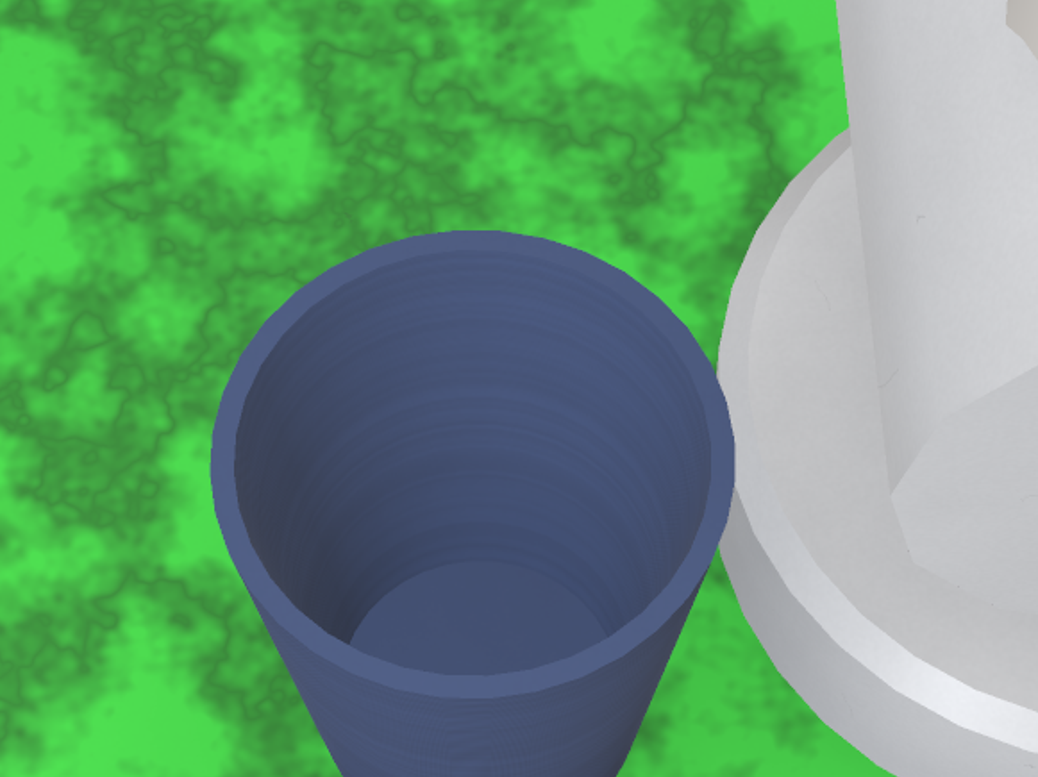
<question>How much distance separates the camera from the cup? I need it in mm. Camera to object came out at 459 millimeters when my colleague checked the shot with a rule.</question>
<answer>459 mm</answer>
